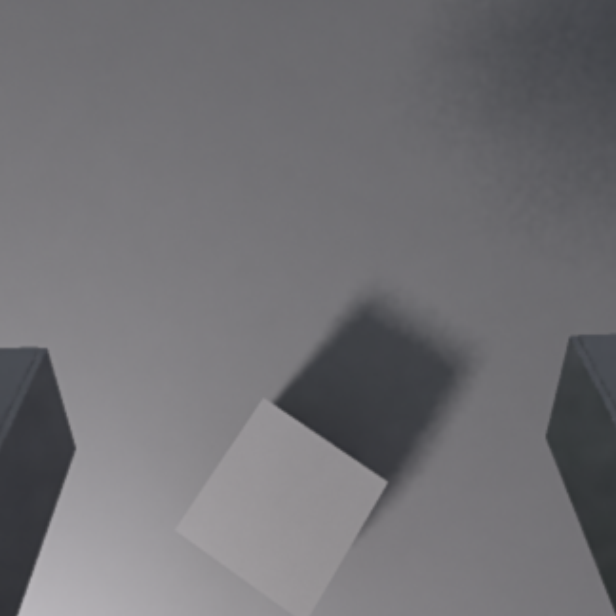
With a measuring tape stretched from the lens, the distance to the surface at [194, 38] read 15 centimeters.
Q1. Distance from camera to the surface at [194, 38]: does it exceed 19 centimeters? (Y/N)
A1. N

